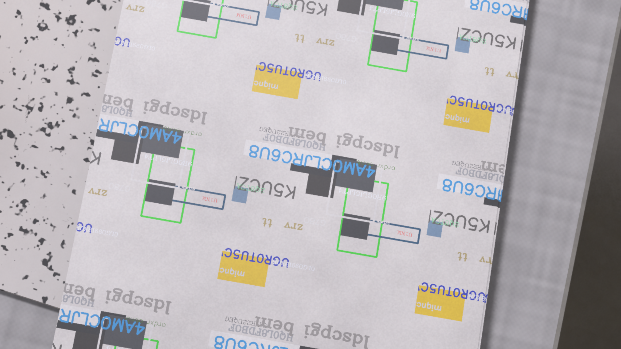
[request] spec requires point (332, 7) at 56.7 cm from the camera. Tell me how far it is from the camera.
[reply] Approx. 69.7 cm
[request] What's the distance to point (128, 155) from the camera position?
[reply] Approx. 67.7 cm
